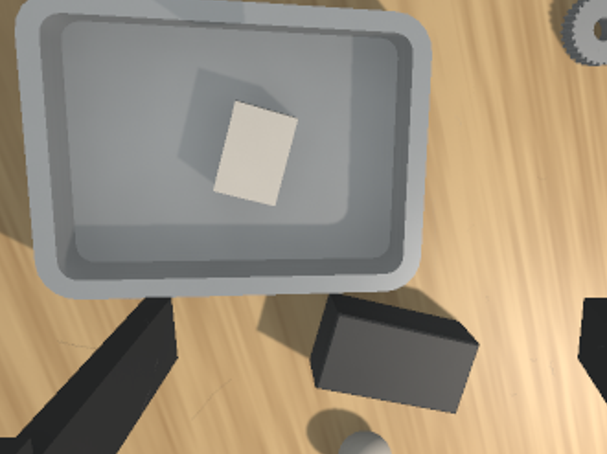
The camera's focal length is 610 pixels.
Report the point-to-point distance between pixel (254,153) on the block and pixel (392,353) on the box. 0.095 metres
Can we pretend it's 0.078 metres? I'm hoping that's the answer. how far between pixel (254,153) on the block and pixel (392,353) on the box 0.095 metres
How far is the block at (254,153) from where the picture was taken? 0.228 metres
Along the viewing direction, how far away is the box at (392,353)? 0.24 metres
